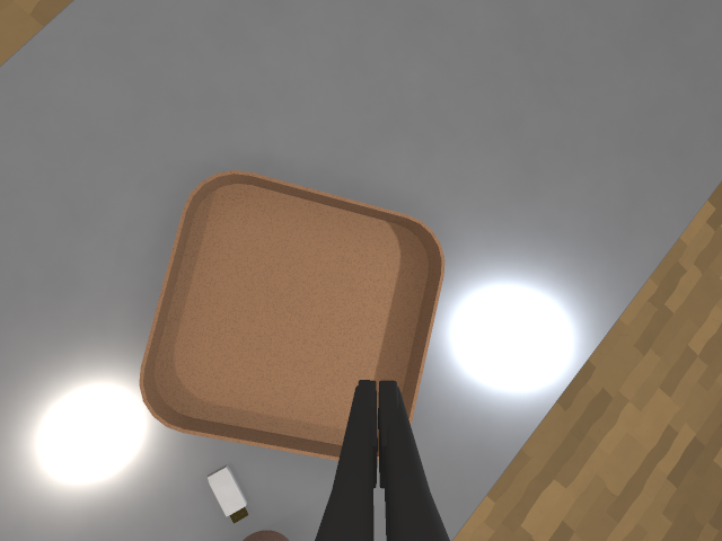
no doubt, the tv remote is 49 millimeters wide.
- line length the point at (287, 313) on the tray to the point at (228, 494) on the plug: 165 millimeters
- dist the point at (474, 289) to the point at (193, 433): 287 millimeters
